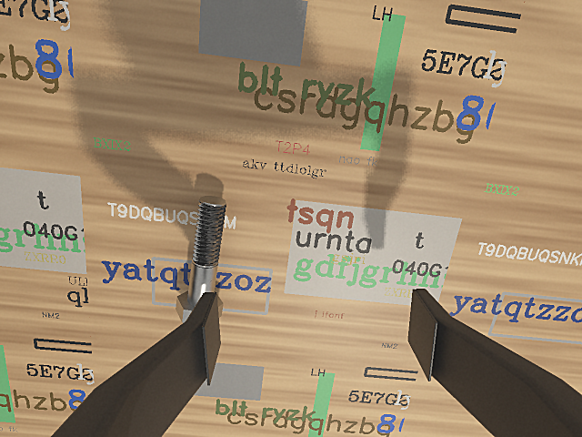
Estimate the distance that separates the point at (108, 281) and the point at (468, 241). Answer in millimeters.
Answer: The Euclidean distance from the point at (108, 281) to the point at (468, 241) measures 173 mm.
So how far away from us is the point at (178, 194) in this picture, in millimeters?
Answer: The point at (178, 194) is at a depth of 167 mm.
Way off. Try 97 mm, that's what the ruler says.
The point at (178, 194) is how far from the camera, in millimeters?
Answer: The distance between the lens and the point at (178, 194) is 97 mm.
